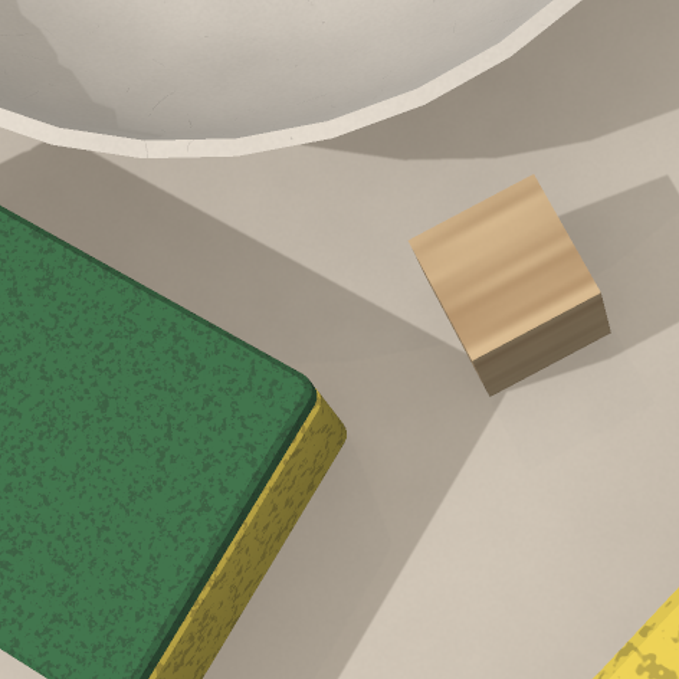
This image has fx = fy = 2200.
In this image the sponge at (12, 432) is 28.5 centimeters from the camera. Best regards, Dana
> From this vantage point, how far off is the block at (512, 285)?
That's 28.8 centimeters.
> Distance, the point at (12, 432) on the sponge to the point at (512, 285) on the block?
I get 6.8 centimeters.
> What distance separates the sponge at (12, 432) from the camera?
28.5 centimeters, as you mentioned.
